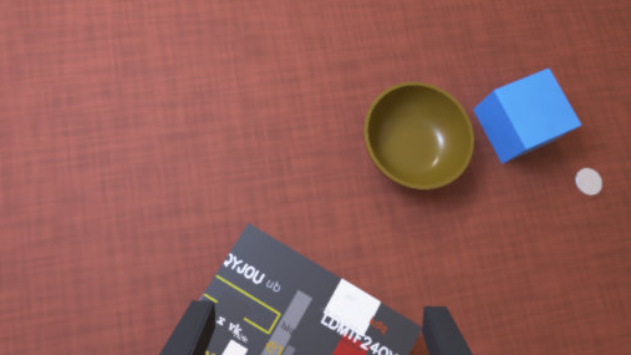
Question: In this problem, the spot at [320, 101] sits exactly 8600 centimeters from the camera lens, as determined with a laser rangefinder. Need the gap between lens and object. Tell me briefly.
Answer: 8600 centimeters can't be right. It looks like about 43 centimeters.

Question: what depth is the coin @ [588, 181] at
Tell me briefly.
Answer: Around 44 centimeters.

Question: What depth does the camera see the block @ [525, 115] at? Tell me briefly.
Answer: Its depth is about 41 centimeters.

